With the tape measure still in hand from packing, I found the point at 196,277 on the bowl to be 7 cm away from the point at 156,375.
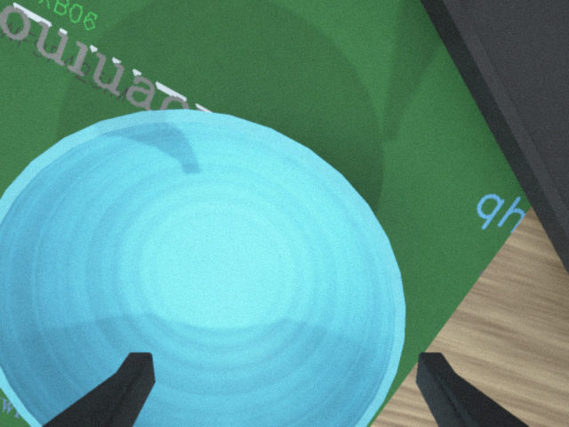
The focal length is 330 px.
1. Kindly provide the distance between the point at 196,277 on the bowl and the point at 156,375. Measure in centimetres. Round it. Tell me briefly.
According to the information above, 7 cm.
